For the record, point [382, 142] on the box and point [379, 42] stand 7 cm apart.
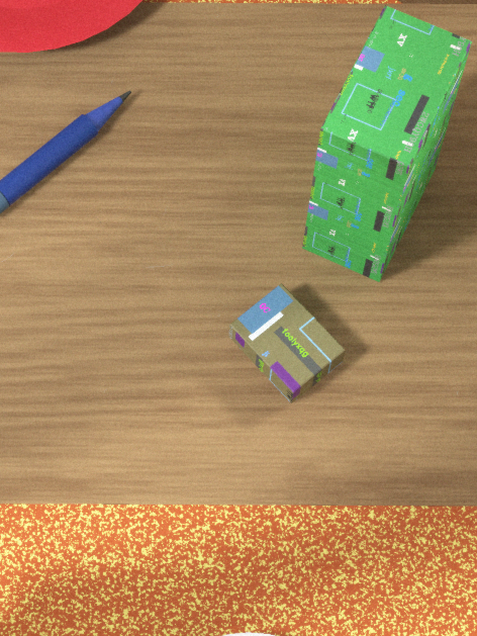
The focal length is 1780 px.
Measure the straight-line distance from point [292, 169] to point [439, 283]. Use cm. approximately 13.5 cm
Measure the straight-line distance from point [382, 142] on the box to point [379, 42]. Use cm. 7 cm
